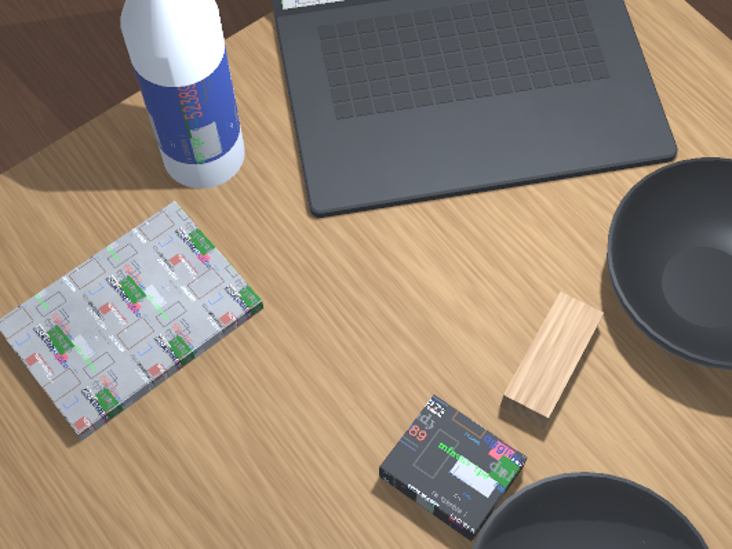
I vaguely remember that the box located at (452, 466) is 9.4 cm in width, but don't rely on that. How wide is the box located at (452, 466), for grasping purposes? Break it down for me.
Distance ≈ 83.0 cm
Opposite edges: (404, 433), (499, 499)
Apparent span = √((499 − 404)² + (499 − 433)²) = 116 px
Focal length ≈ 1060 px
Real span = distance × apparent span ÷ focal length = 83.0 × 116 ÷ 1060 = 9.1 cm
